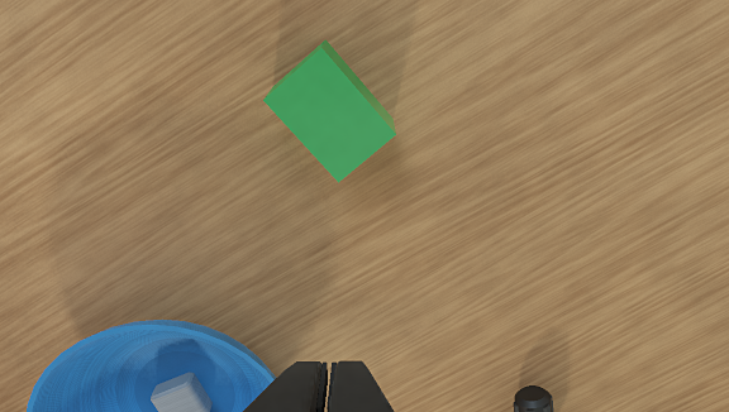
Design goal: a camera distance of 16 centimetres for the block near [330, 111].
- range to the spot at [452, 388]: 43 centimetres
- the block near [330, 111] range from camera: 34 centimetres
